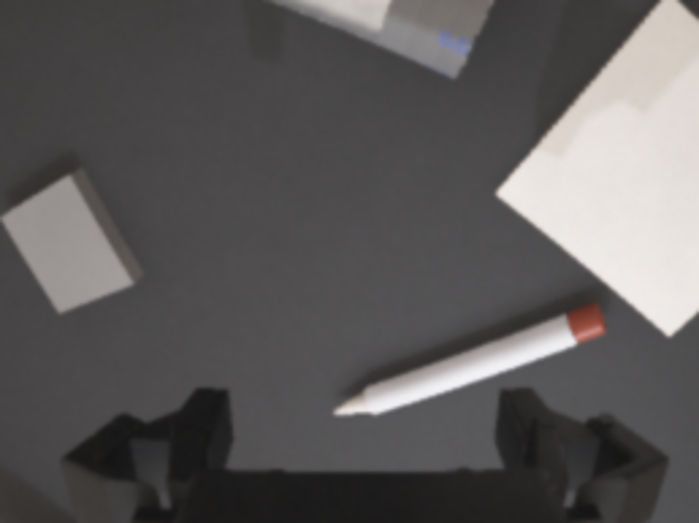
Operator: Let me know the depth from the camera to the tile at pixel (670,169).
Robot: roughly 17.9 cm
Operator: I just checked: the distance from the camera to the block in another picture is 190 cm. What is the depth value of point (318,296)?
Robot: roughly 23.6 cm
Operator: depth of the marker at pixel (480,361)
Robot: roughly 22.1 cm
